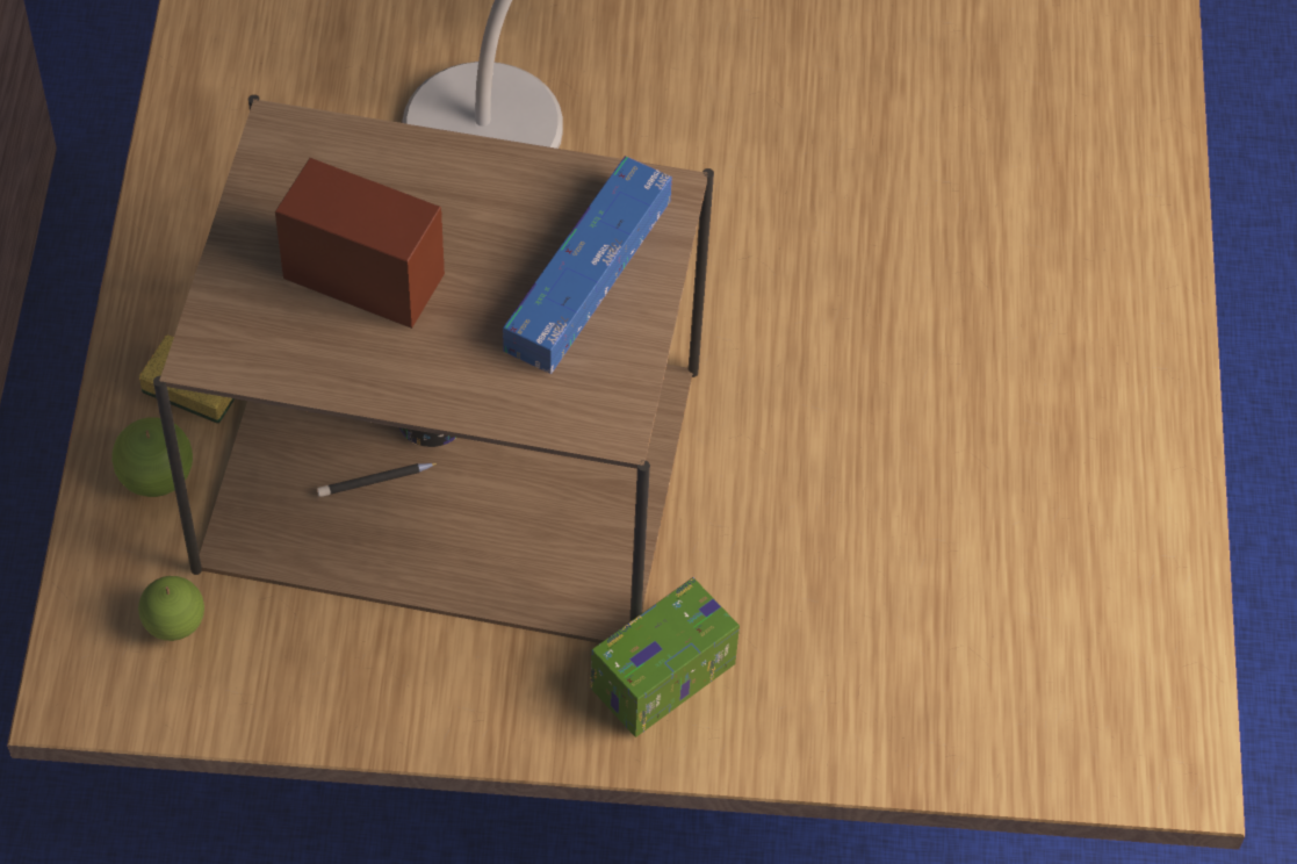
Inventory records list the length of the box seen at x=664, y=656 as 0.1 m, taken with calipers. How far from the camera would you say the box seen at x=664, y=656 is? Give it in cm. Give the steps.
Actual size ≈ 10.0 cm, as given
Edges: (603, 701), (725, 611)
Size in pixels = √((725 − 603)² + (701 − 611)²) = 152 px
Focal length ≈ 2940 px
Depth = focal length × actual size / size in pixels = 2940 × 10.0 / 152 = 193.4 cm
